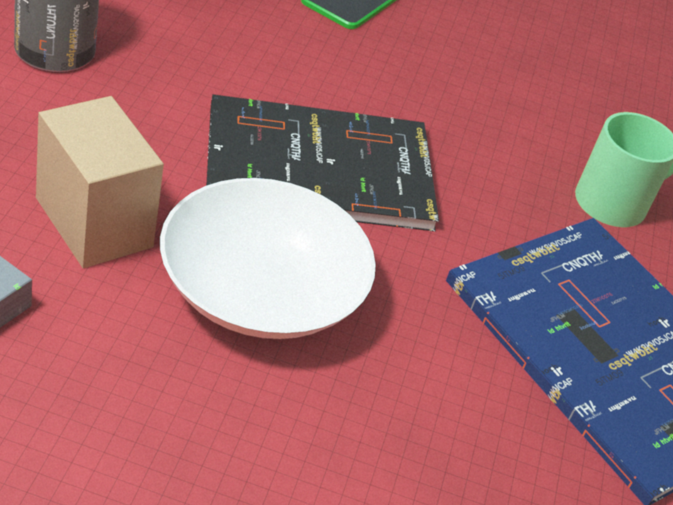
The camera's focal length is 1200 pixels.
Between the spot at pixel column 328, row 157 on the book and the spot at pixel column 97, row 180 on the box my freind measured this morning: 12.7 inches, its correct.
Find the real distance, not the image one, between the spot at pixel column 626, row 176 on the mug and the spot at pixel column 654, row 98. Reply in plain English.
I get 11.9 inches.
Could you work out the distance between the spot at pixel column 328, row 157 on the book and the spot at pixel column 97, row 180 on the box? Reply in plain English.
Straight line: 12.7 inches.
